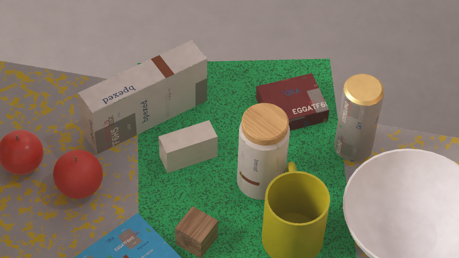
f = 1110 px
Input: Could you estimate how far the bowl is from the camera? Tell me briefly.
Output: About 1.49 meters.
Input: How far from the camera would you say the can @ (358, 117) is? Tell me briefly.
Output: 1.45 meters from the camera.
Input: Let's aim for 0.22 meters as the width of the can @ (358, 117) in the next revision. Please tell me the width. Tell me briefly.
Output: 0.05 meters or so.
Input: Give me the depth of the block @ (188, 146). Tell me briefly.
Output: The depth is 1.48 meters.
